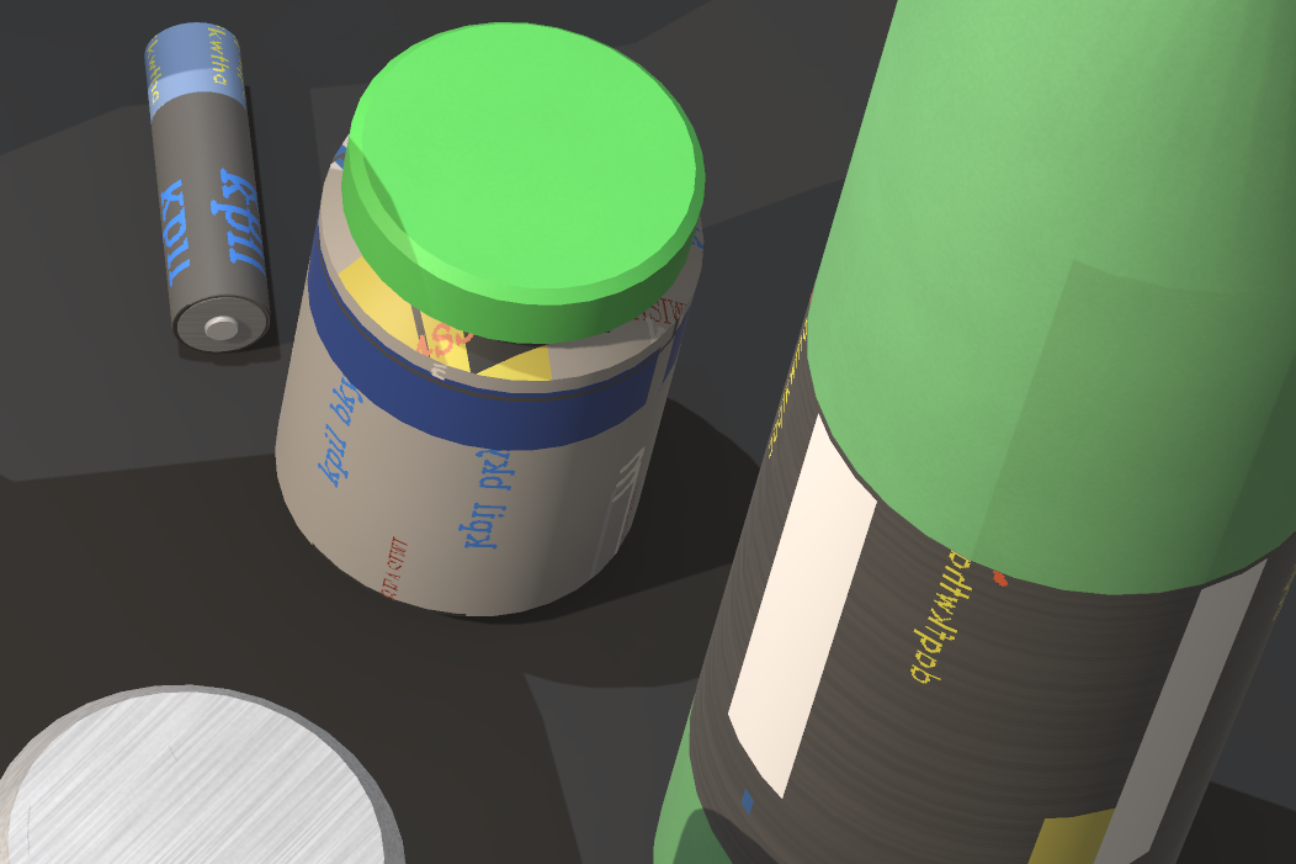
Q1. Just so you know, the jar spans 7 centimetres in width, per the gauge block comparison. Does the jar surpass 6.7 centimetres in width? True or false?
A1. true

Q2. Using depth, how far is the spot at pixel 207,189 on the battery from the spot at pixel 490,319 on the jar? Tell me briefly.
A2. I get 12.3 centimetres.

